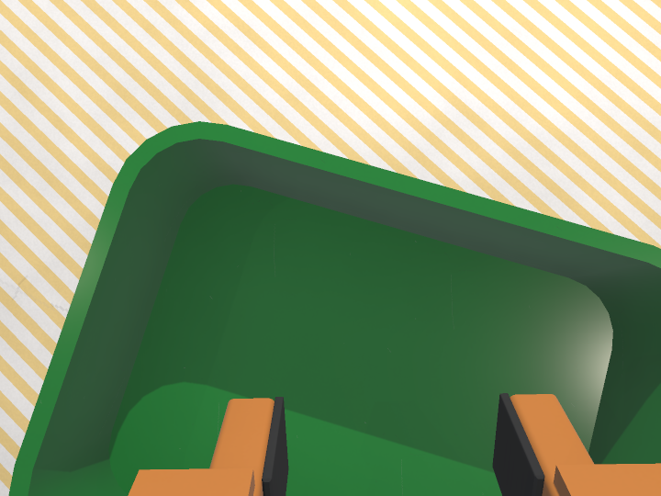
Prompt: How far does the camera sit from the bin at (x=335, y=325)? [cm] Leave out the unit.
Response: 19.7

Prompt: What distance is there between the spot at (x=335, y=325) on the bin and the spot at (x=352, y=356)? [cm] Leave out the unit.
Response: 1.2

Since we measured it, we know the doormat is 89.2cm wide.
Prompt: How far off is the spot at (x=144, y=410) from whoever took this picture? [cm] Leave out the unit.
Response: 19.4

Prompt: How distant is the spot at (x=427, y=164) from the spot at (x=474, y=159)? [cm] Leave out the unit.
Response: 1.7

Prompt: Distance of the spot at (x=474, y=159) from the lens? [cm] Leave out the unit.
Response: 20.7

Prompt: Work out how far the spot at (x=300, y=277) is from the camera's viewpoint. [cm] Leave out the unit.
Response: 19.9

